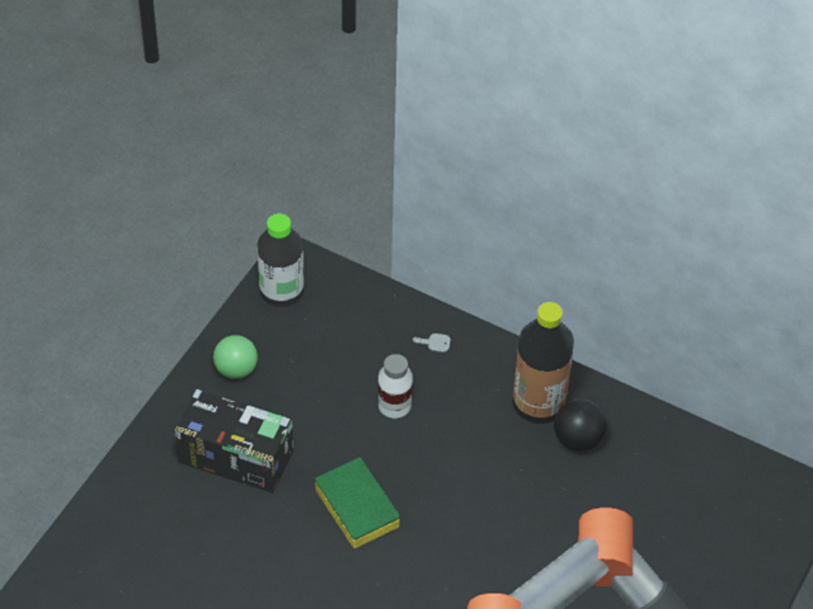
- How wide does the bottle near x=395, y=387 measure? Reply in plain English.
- Approximately 0.04 m.
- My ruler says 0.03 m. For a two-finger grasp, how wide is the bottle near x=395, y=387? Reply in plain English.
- 0.03 m wide.
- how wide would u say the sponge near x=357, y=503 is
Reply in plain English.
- 0.05 m
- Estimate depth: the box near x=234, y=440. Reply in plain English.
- 1.96 m.
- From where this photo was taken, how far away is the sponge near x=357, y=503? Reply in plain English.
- It's 1.96 m away.
